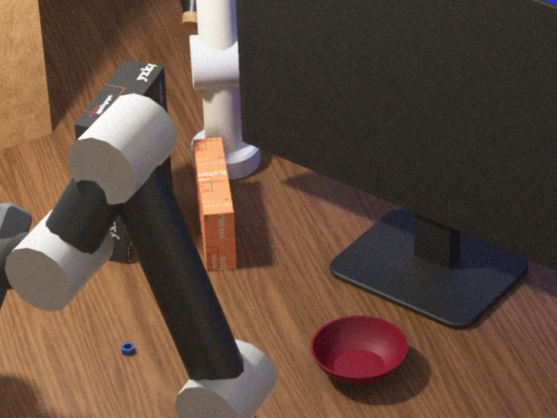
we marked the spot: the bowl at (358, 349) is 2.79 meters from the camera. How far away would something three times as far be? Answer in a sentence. That would be 8.37 meters.
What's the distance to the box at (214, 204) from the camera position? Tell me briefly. 2.89 meters from the camera.
